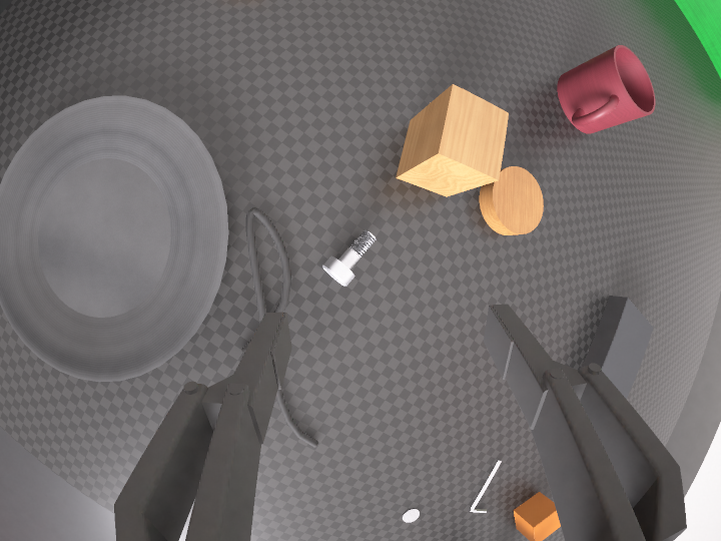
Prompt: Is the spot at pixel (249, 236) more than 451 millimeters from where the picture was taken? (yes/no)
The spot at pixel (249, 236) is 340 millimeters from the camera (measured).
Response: no

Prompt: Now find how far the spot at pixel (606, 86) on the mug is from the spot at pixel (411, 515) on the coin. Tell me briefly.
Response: Straight line: 639 millimeters.

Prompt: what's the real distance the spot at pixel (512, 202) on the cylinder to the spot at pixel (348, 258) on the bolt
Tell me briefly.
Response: Straight line: 209 millimeters.

